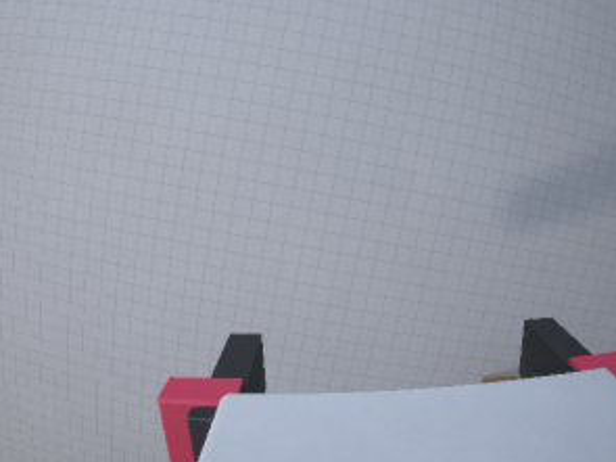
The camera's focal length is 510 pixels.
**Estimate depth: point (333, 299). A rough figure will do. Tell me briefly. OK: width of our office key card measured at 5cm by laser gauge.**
Close to 26cm.

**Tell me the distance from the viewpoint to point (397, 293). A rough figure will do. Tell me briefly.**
About 26cm.

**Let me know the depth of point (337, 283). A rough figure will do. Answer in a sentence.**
It's about 26cm away.

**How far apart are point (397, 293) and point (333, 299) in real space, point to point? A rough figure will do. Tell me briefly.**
Straight line: 3cm.

